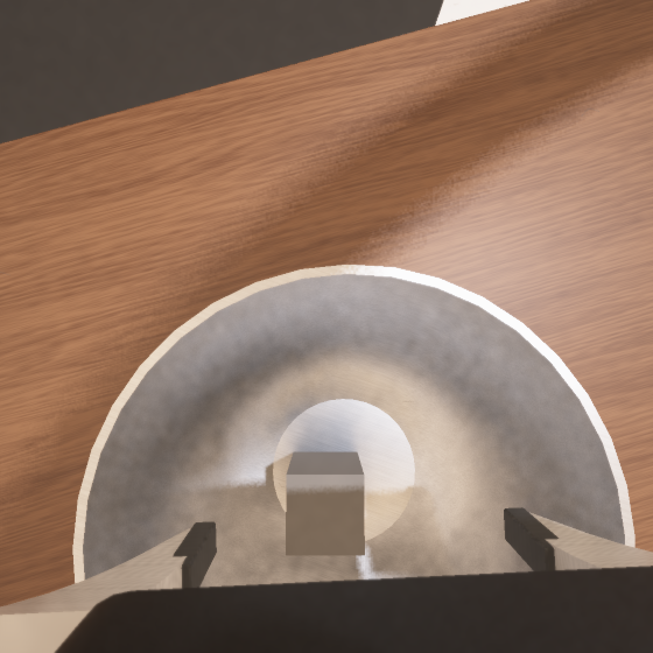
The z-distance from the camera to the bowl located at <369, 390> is 17 centimeters.
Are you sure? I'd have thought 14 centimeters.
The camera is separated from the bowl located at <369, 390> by 17 centimeters.
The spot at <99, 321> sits 18 centimeters from the camera.
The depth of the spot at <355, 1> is 50 centimeters.
